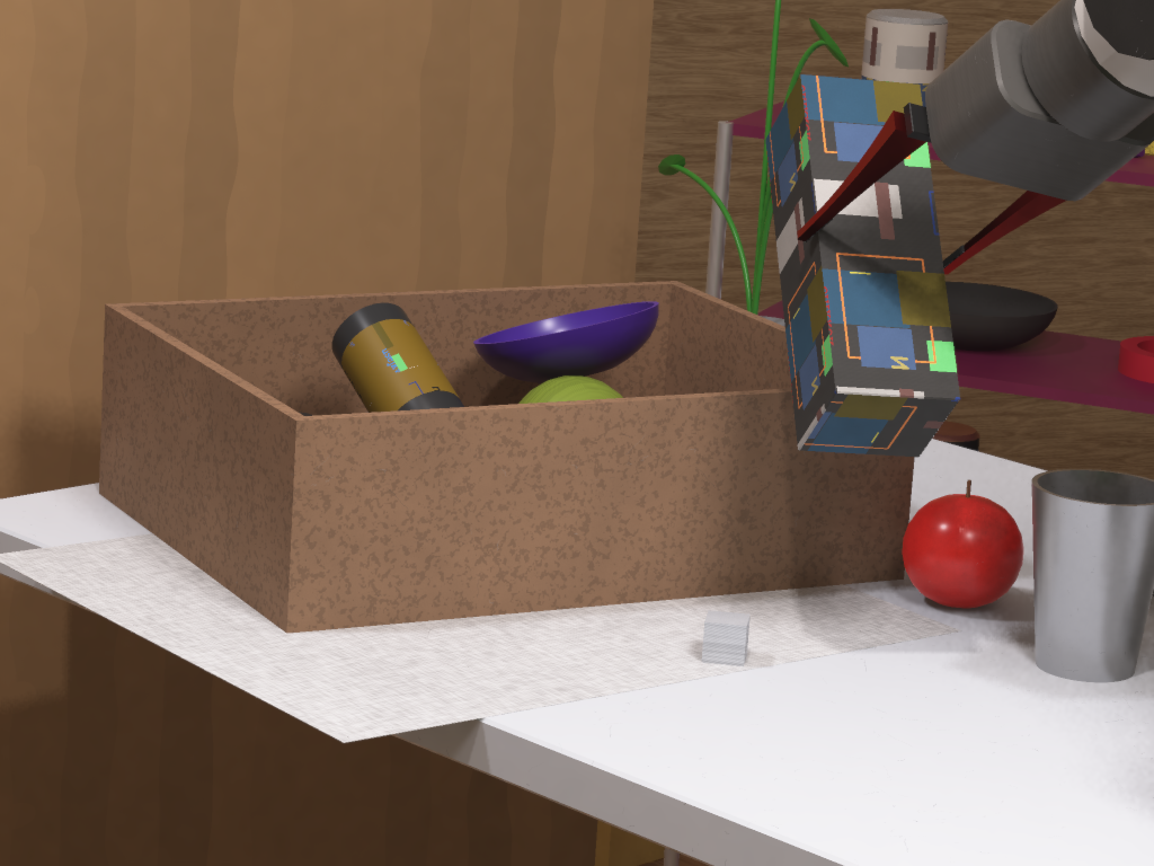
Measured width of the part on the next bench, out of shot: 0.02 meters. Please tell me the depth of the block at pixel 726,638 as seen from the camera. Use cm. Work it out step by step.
Physical size: about 2.5 cm
Opposite edges: (703, 636), (748, 640)
Apparent size = sqrt((748 - 703)^2 + (640 - 636)^2) = 45 px
Focal length: about 3550 px
Depth = focal length * physical size / apparent size = 3550 * 2.5 / 45 = 197.2 cm
